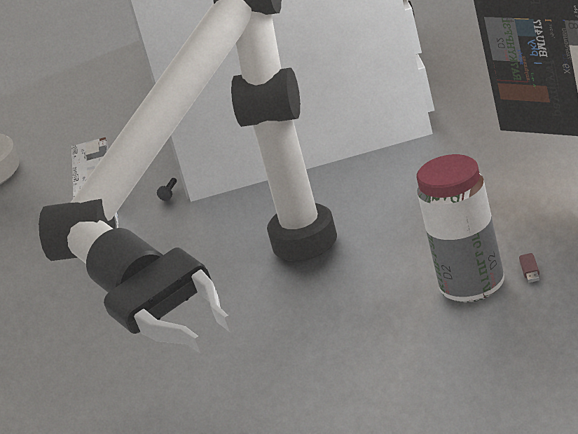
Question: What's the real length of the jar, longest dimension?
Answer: It comes to about 0.16 m.

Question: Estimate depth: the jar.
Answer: The jar sits about 1.93 m away.

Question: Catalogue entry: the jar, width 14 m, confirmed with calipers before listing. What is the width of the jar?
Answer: 14 m can't be right. It looks like about 0.07 m.

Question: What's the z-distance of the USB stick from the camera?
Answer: Approximately 2 m.

